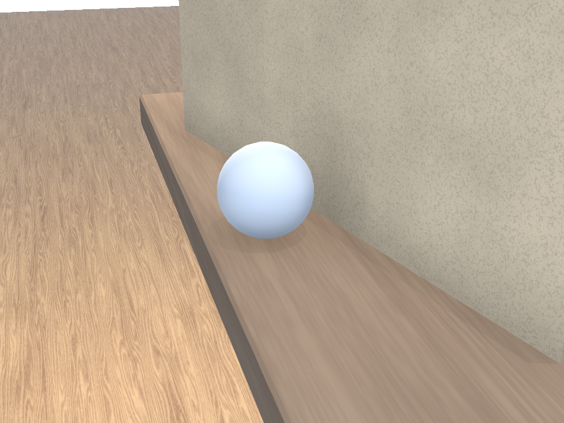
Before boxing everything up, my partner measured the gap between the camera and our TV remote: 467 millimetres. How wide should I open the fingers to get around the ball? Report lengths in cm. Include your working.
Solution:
Distance: about 48.4 cm
Edges: (231, 224), (299, 156)
Size in pixels = sqrt((299 - 231)^2 + (224 - 156)^2) = 96 px
Focal length: about 850 px
Actual size = distance * size in pixels / focal length = 48.4 * 96 / 850 = 5.5 cm
